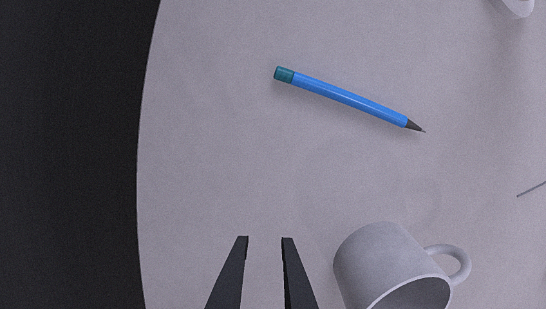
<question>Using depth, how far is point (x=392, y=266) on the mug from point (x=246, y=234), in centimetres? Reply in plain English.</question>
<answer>Straight line: 11.7 cm.</answer>
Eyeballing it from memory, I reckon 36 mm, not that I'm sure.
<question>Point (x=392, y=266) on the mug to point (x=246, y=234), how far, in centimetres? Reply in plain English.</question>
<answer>They're about 11.7 cm apart.</answer>
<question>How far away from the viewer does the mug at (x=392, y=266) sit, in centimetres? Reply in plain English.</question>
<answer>Around 14.7 cm.</answer>
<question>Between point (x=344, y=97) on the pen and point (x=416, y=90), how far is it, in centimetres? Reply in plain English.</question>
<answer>Somewhere around 6.6 cm.</answer>
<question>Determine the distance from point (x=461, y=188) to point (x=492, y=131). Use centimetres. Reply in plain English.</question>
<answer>The distance is about 6.6 cm.</answer>
